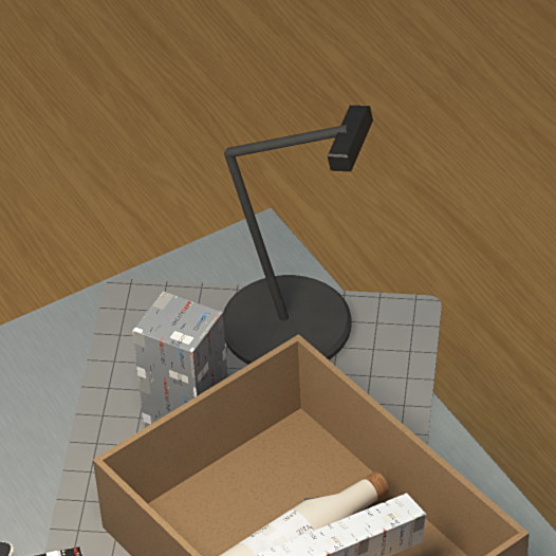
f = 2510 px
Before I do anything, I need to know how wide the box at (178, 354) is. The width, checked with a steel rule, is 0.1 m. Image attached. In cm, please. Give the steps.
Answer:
Physical size = 10.0 cm (given)
There's nothing to calculate: the width is 10.0 cm.
